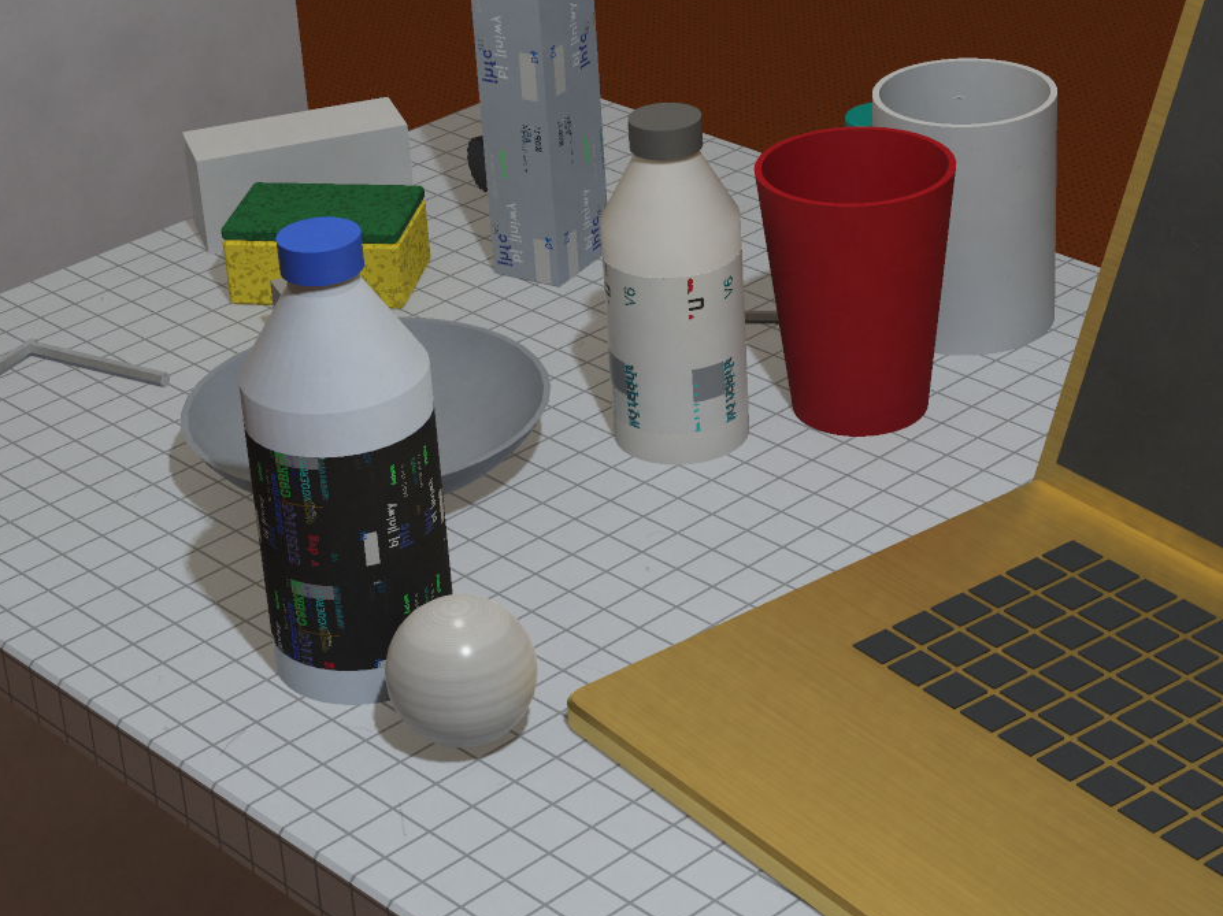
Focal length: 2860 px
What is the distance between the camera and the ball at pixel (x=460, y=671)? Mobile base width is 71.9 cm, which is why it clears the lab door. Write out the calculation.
Actual size ~ 5.3 cm
Edge pixels: (385, 670), (537, 670)
Size in the image = 537 - 385 = 152 px
Depth = focal length * actual size / size in the image = 2860 * 5.3 / 152 = 99.7 cm
